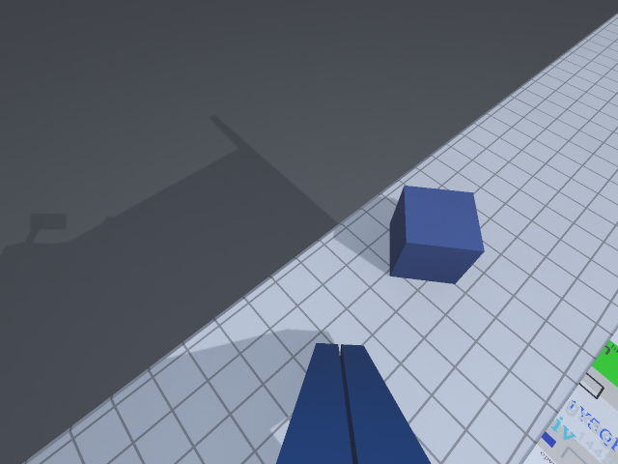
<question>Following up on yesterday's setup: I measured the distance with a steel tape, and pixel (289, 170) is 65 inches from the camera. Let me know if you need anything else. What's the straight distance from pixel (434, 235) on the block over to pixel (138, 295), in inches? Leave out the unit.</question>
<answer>53.8</answer>
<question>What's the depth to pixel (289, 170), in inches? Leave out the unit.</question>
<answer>65</answer>
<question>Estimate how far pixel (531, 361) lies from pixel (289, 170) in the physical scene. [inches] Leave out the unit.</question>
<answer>61.8</answer>
